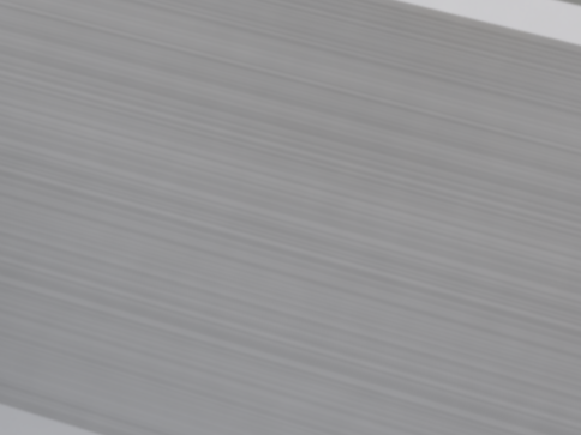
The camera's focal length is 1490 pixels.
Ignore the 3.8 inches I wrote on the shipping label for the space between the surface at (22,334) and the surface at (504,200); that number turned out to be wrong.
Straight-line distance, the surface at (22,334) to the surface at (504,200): 6.8 inches.
